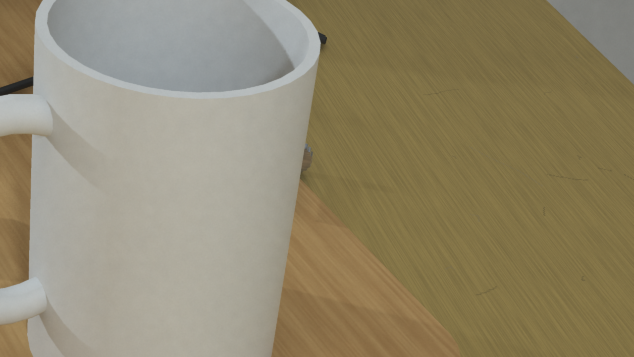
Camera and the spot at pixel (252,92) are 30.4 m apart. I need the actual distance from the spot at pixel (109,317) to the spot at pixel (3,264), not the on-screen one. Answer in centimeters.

7.9 cm

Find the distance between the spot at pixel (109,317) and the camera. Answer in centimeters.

33.4 cm

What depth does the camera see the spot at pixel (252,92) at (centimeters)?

Roughly 30.4 cm. The 30.4 m figure must have the wrong number or unit.

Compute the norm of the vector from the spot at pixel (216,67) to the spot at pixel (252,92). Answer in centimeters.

6.8 cm

